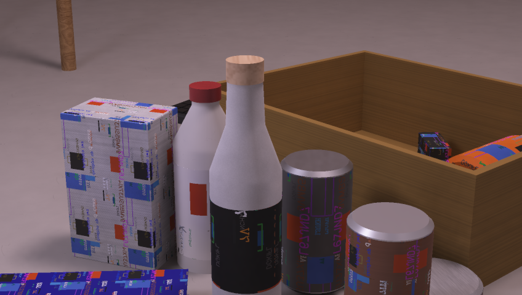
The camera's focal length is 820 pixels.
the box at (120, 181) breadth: 10.5 cm
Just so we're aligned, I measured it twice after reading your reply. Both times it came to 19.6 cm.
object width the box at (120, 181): 19.6 cm
